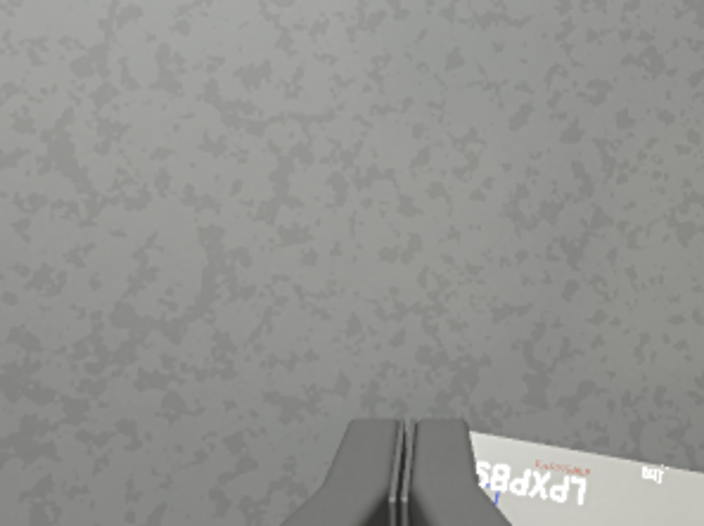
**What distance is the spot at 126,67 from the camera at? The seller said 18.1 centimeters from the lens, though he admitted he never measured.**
16.9 centimeters.

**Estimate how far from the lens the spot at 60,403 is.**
16.7 centimeters.

